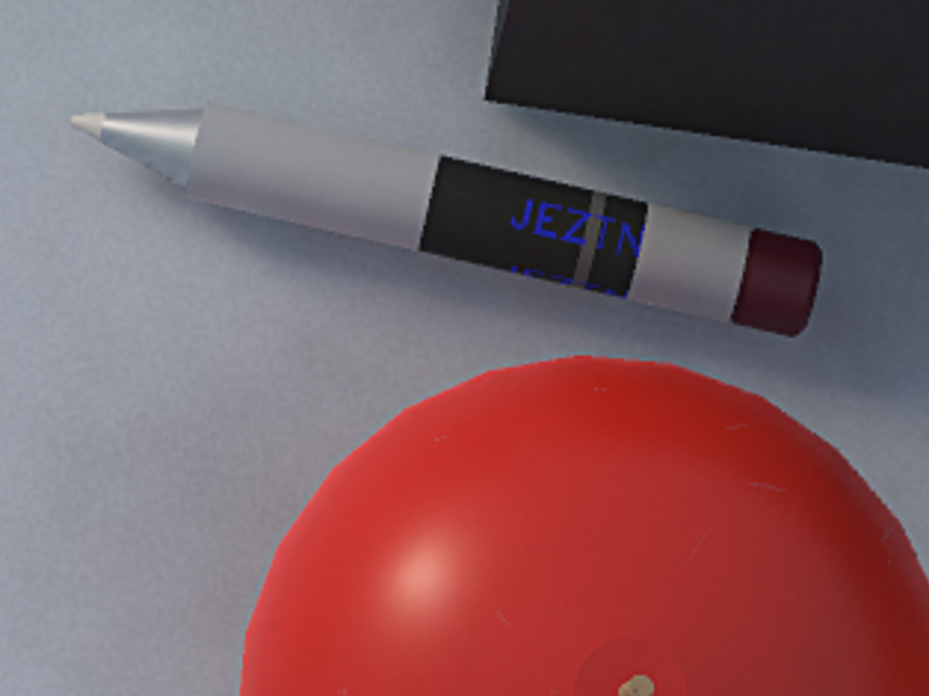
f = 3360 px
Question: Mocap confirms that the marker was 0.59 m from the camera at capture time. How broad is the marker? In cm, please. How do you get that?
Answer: Depth = 59.0 cm (your figure)
Opposite edges: (433, 254), (454, 159)
Span in the image = √((454 − 433)² + (254 − 159)²) = 97 px
True span = depth × span in the image / focal length = 59.0 × 97 / 3360 = 1.7 cm
